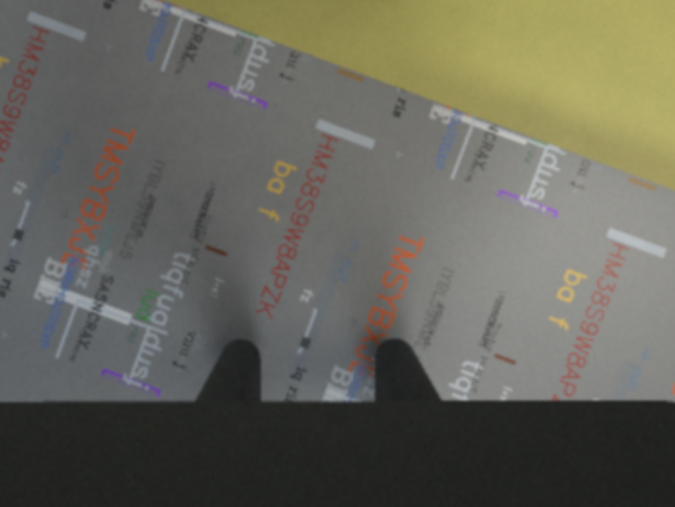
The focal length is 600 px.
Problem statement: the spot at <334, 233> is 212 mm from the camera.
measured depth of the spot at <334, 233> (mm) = 212
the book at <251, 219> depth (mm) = 210
